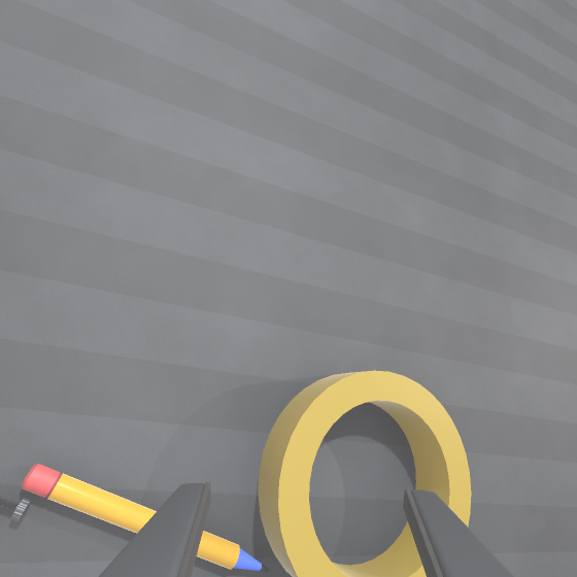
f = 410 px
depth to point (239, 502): 182 mm.
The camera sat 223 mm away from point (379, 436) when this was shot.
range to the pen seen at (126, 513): 160 mm.
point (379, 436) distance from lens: 223 mm.
